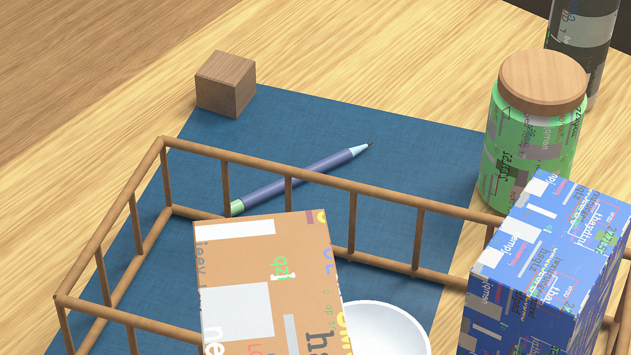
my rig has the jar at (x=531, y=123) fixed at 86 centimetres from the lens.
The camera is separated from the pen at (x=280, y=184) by 95.1 centimetres.
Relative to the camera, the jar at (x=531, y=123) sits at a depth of 86 centimetres.
